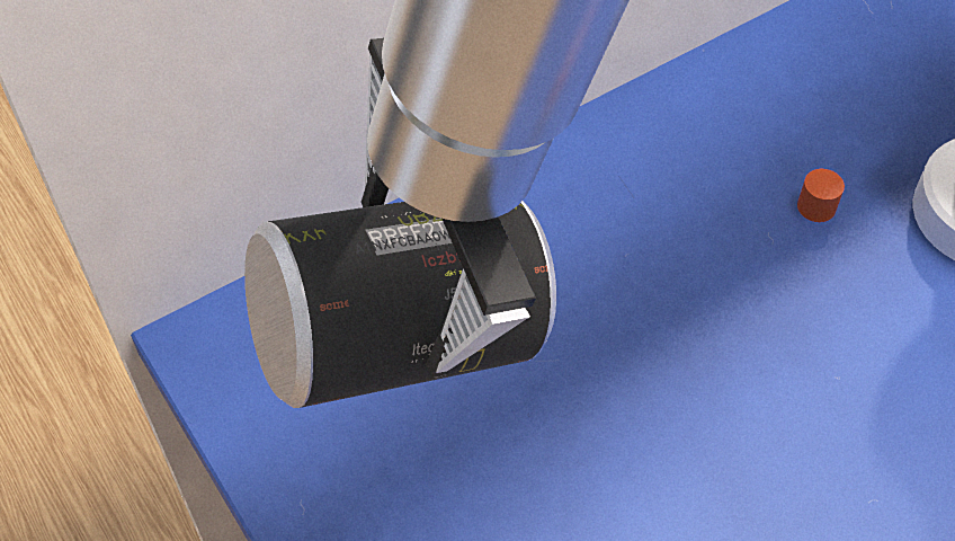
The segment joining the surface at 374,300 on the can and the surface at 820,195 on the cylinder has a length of 0.505m.
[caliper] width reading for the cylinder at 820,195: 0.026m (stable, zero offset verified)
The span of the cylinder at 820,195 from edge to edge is 0.026m.
